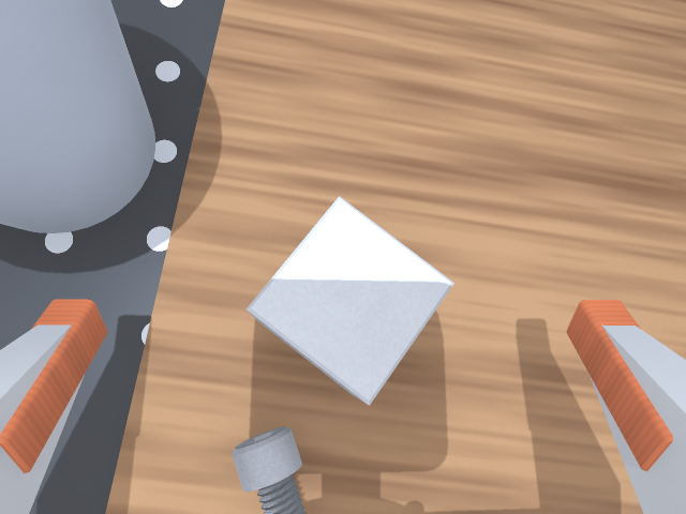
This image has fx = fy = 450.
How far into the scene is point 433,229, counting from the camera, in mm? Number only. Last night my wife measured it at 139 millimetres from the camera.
139
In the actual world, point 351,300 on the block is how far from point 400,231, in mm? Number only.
46
